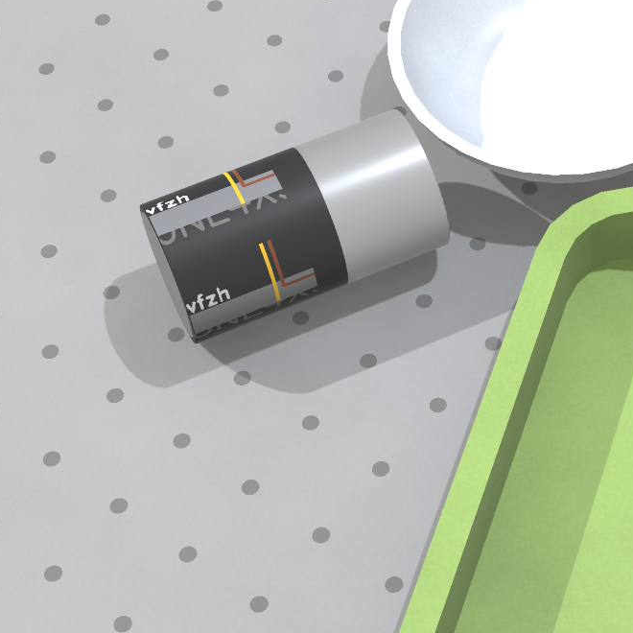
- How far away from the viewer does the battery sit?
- 47.3 cm
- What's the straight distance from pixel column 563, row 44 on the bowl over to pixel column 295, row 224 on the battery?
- 9.6 cm
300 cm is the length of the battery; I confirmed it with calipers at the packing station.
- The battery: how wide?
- 3.2 cm
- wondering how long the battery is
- It looks closer to 6.3 cm, so I'd double-check that 300 cm.
